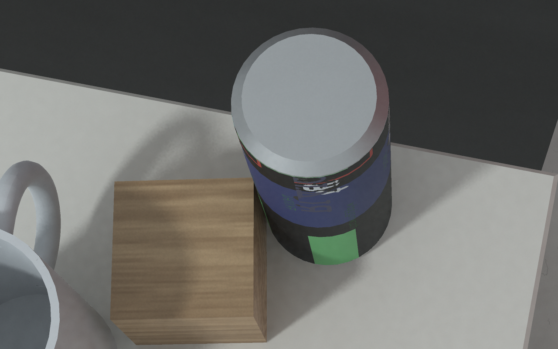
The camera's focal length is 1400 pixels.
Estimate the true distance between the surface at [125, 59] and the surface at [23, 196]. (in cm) 42 centimetres
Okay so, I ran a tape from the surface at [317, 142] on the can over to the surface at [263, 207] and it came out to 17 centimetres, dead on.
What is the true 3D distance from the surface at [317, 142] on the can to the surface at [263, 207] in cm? 17 centimetres
